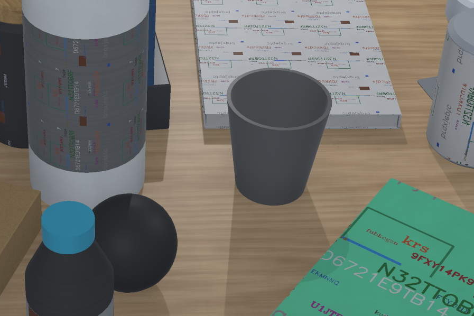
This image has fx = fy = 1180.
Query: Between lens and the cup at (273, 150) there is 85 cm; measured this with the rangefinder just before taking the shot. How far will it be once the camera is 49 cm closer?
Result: 36 cm
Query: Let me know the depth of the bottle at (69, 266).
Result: 66.2 cm
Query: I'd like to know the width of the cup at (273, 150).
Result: 6.8 cm
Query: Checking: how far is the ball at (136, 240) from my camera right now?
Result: 77.2 cm
